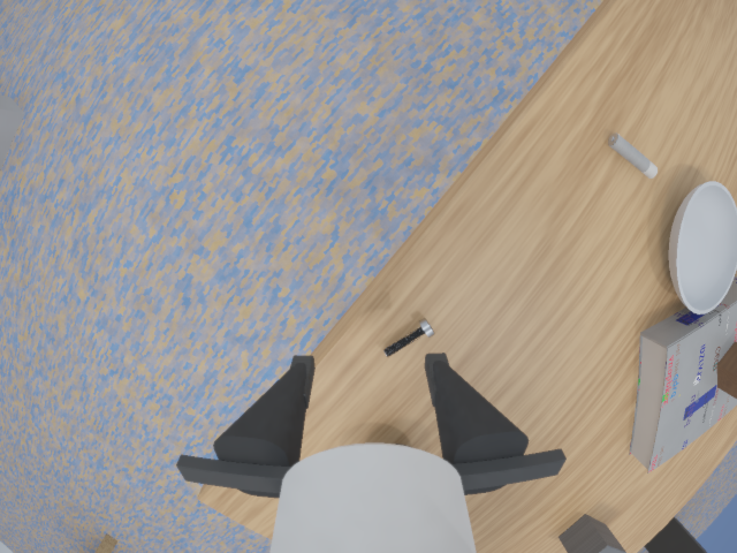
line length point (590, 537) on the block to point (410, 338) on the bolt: 28.8 cm
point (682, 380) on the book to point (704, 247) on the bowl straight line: 11 cm
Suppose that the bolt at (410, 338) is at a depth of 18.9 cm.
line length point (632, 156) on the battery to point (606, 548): 31.7 cm
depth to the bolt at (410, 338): 18.9 cm
